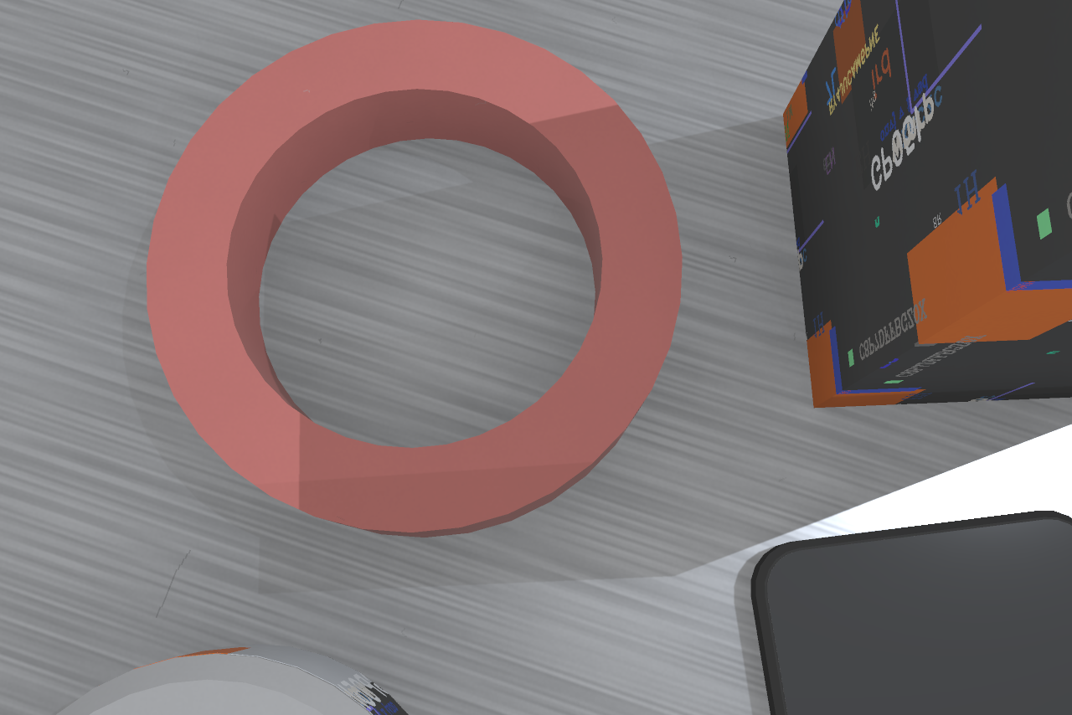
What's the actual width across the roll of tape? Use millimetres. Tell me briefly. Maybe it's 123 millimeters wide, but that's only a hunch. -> 107 mm
